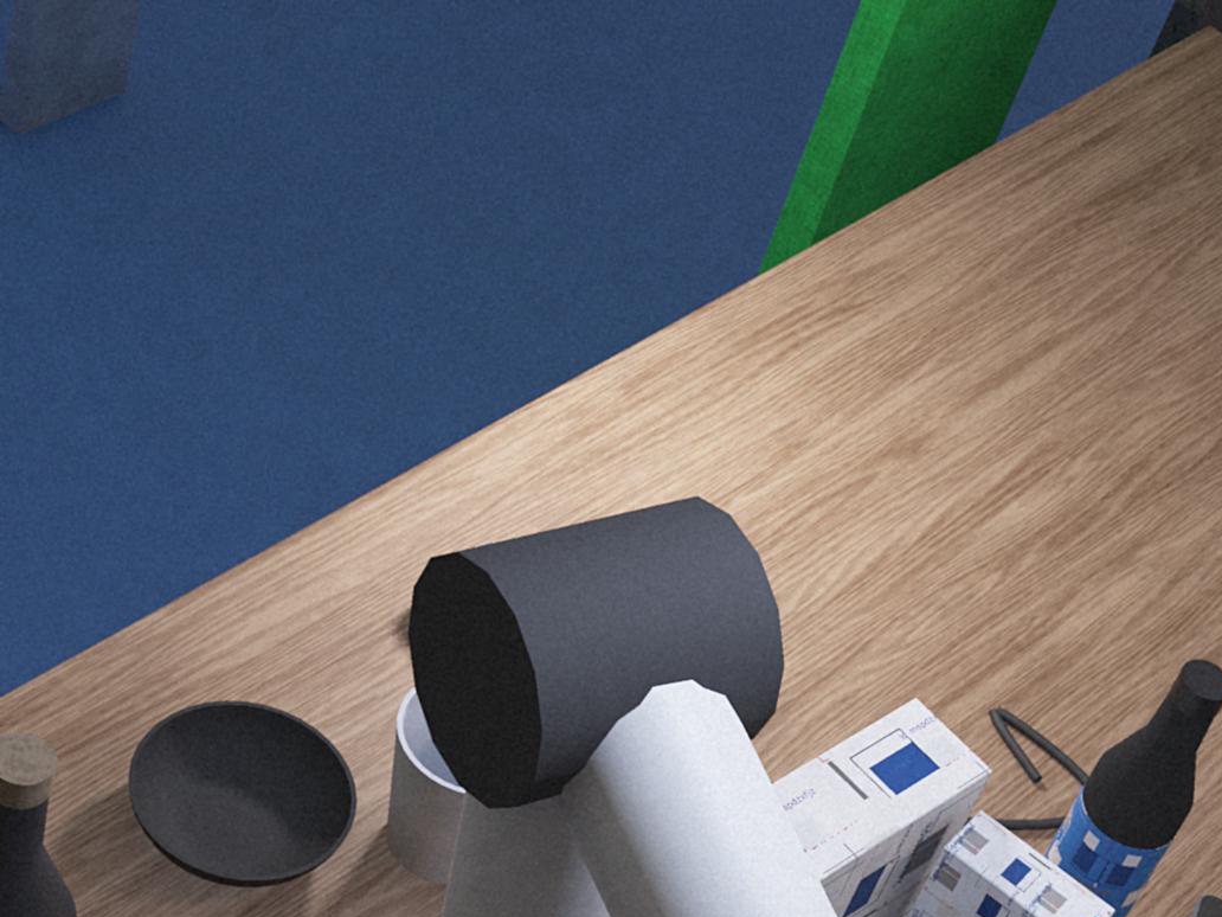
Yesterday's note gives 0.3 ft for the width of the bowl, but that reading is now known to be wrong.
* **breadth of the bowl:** 0.4 ft.
